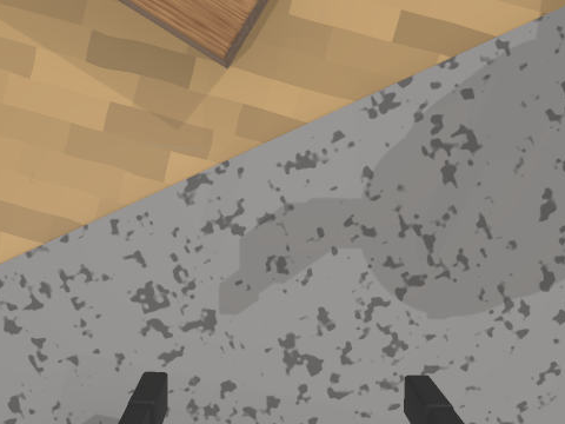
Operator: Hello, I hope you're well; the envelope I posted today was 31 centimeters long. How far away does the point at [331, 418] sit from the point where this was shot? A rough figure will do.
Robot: about 23 centimeters
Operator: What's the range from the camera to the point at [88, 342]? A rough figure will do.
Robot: about 22 centimeters
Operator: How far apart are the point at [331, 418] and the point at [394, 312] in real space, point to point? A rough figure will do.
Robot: about 5 centimeters
